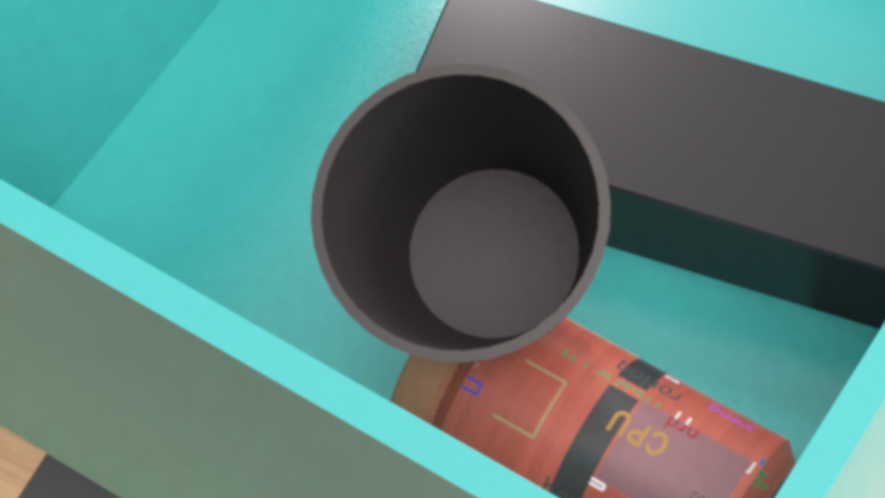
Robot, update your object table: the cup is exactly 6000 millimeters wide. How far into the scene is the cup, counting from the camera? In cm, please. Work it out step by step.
6000 millimeters can't be right, so I'll go by the picture.
Actual span ≈ 8.0 cm
Edges: (311, 213), (609, 213)
Span in the image = 609 - 311 = 298 px
Focal length ≈ 2550 px
Depth = focal length * actual span / span in the image = 2550 * 8.0 / 298 = 68.5 cm
